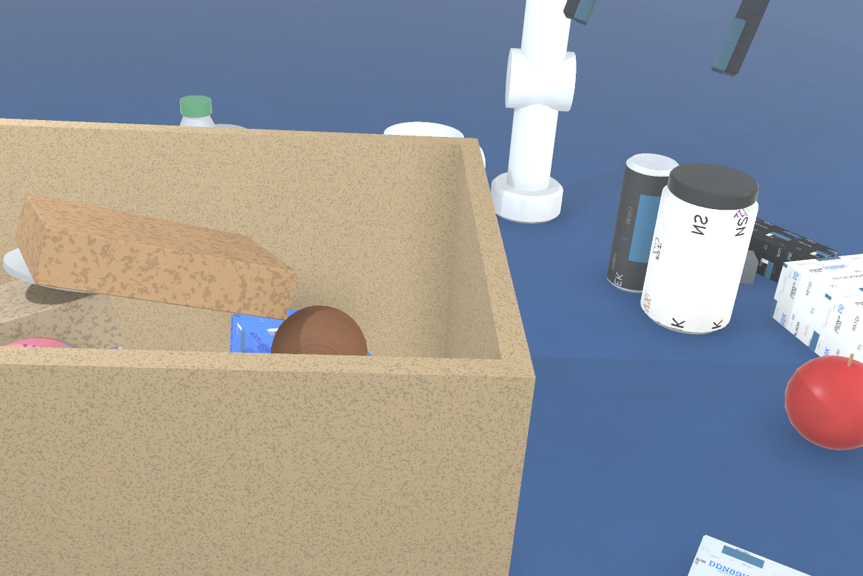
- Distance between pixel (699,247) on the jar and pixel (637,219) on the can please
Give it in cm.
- That's roughly 8.8 cm.
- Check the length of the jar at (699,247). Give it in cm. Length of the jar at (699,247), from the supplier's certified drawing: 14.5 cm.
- You said it's 14.5 cm.
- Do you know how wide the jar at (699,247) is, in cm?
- 7.6 cm
